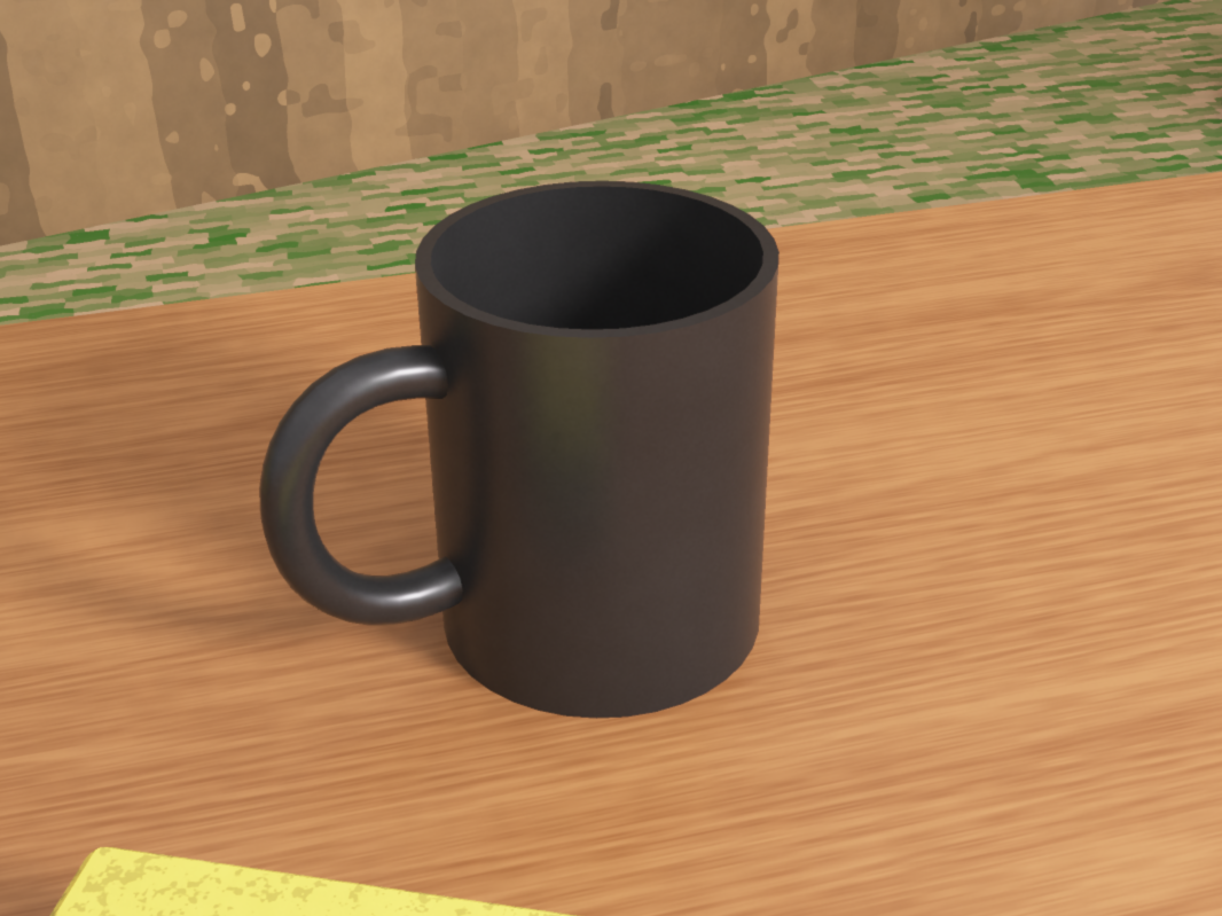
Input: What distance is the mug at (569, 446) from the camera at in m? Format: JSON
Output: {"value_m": 0.289}
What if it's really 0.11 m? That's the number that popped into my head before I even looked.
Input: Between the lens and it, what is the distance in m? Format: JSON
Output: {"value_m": 0.289}
